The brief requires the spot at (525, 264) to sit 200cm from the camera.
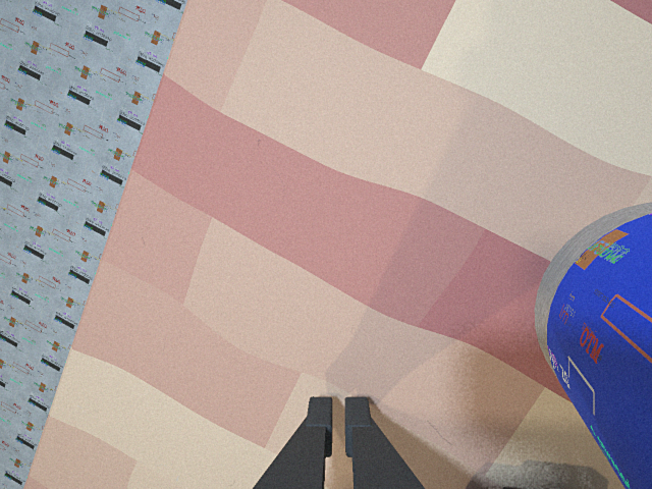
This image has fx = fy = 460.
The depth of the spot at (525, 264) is 14.4cm.
